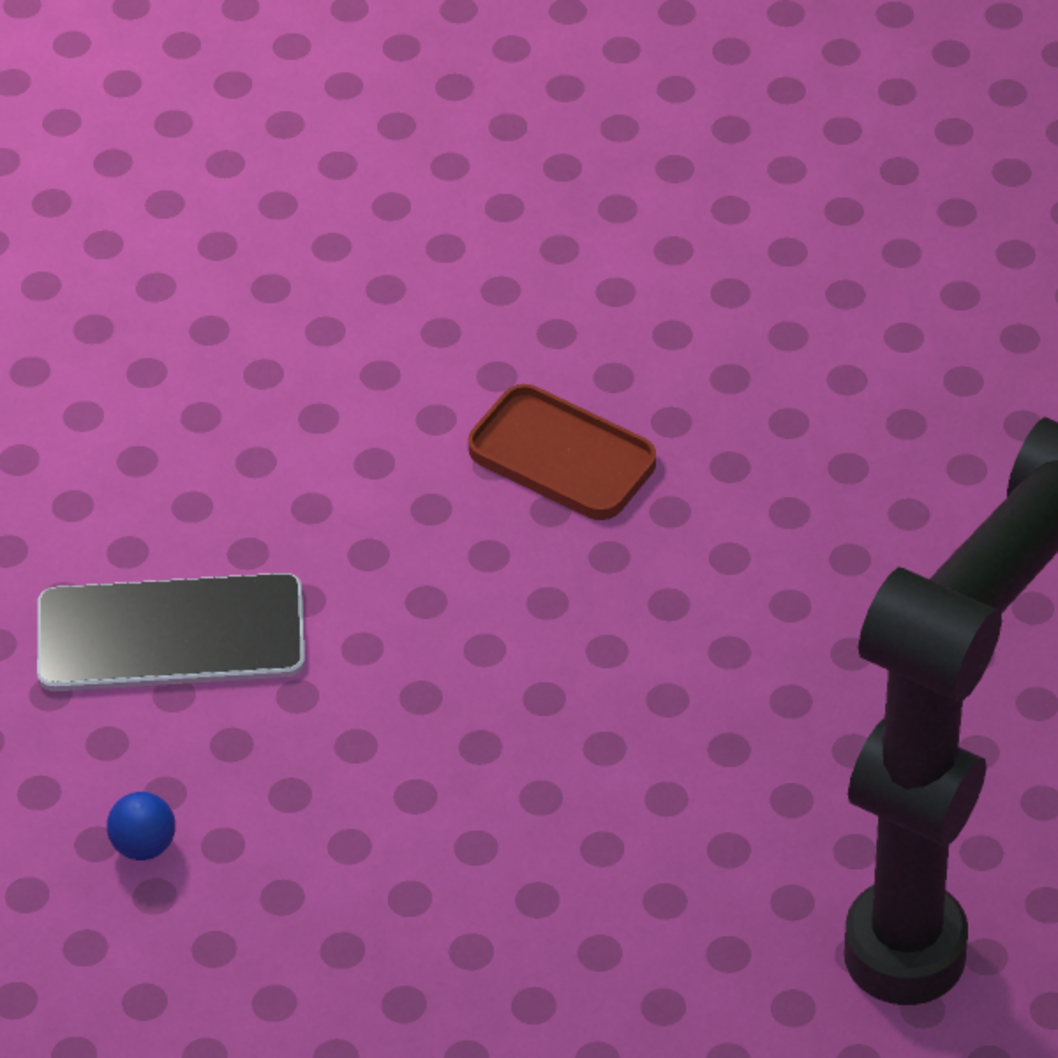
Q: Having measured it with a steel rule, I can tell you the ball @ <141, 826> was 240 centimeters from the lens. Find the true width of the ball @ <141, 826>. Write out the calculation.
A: Distance from the camera ≈ 240.0 cm (your figure)
Edges: (106, 826), (175, 826)
Size in pixels = 175 - 106 = 69 px
Focal length ≈ 4850 px
True size = distance from the camera × size in pixels / focal length = 240.0 × 69 / 4850 = 3.4 cm
